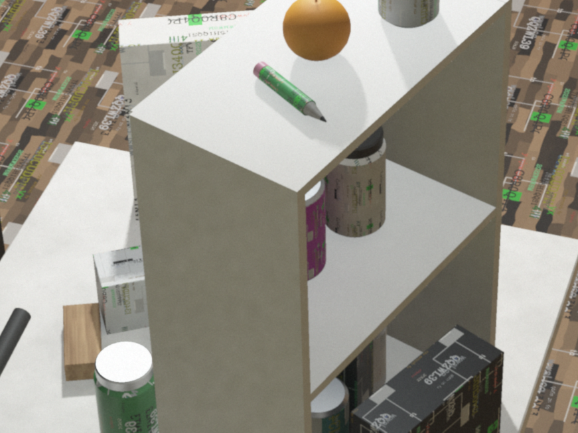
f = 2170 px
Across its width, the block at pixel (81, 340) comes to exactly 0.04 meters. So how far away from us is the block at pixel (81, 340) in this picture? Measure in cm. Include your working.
True size = 4.0 cm (given)
Opposite edges: (64, 342), (101, 341)
Size in the image = √((101 − 64)² + (342 − 341)²) = 37 px
Distance from the camera = focal length × true size / size in the image = 2170 × 4.0 / 37 = 234.6 cm
